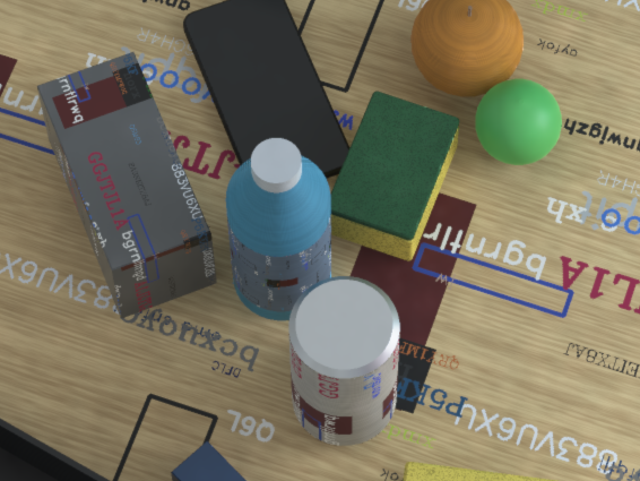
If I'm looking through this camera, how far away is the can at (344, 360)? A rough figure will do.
1.6 m
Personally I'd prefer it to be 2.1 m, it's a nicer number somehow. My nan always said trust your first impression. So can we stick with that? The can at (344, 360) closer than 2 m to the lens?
Yes
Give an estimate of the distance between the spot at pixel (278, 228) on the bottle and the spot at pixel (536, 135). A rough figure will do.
0.2 m
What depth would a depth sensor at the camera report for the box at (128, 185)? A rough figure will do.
1.6 m
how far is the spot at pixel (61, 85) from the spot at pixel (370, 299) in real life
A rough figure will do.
0.3 m
